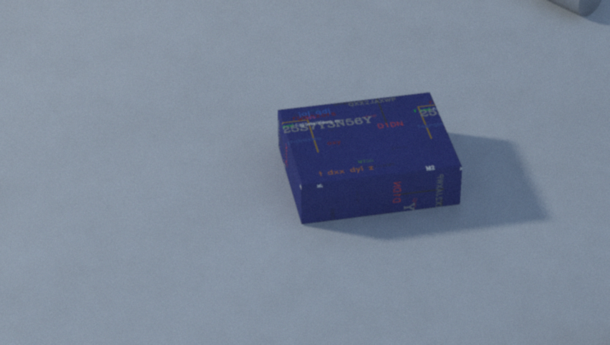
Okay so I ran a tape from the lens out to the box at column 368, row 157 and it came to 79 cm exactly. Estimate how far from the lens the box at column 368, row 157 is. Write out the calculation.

Depth = 79.0 cm (given)
No estimate is needed, so the answer is 79.0 cm.
